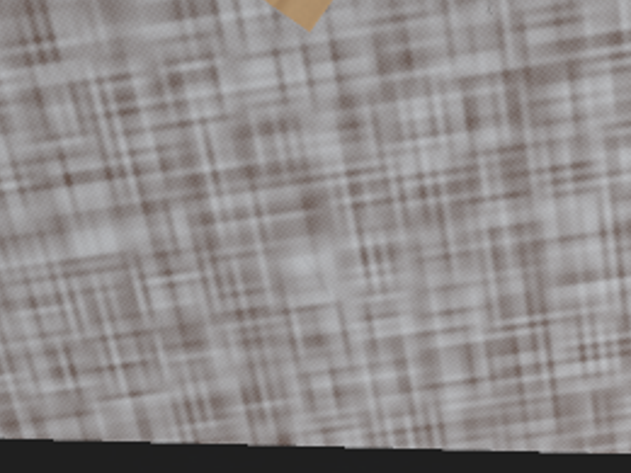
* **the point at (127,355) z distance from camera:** 10.6 inches
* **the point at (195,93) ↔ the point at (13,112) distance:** 1.5 inches
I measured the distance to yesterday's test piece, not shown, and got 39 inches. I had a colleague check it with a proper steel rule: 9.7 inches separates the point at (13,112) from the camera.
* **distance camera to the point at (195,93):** 9.5 inches
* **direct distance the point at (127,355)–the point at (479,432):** 3.2 inches
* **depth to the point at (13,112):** 9.7 inches
